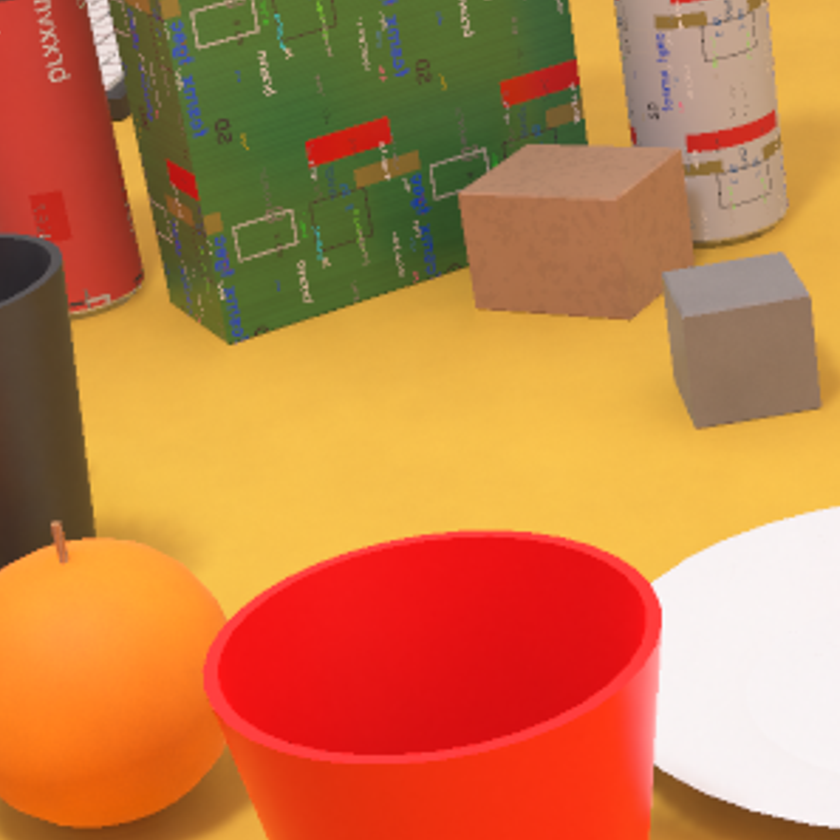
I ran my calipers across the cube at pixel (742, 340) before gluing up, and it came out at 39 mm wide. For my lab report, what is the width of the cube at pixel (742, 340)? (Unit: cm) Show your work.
Actual span = 3.9 cm (your figure)
There's nothing to calculate: the width is 3.9 cm.
